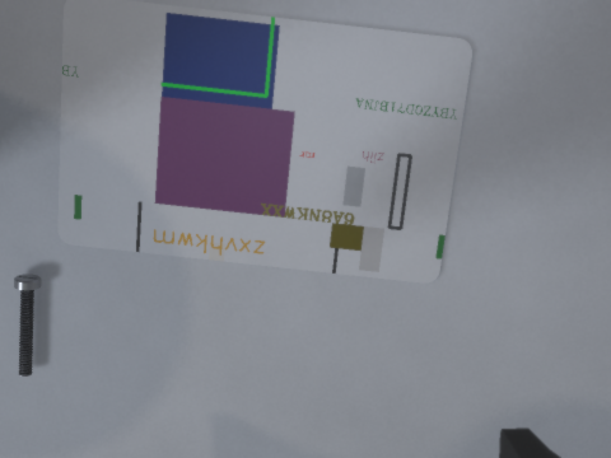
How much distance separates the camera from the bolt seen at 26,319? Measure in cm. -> Close to 17.1 centimetres.
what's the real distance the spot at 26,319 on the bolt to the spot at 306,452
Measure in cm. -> Close to 7.2 centimetres.
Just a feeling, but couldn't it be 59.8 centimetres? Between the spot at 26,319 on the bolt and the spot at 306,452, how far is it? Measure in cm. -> Roughly 7.2 centimetres.
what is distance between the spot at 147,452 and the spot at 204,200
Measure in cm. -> They're about 6.4 centimetres apart.
